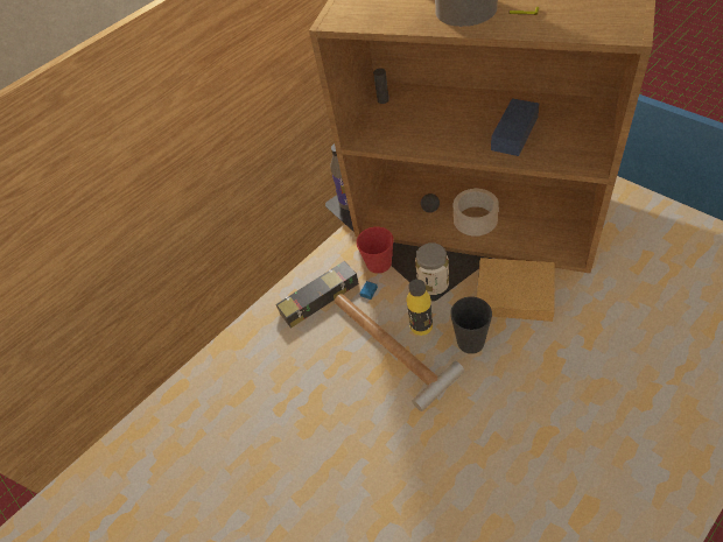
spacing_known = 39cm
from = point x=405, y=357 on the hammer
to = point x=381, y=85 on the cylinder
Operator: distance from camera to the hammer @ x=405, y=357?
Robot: 82cm
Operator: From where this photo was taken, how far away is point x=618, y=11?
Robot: 63cm
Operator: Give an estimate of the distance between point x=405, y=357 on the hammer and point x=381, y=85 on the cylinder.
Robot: 39cm
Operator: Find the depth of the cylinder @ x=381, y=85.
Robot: 86cm
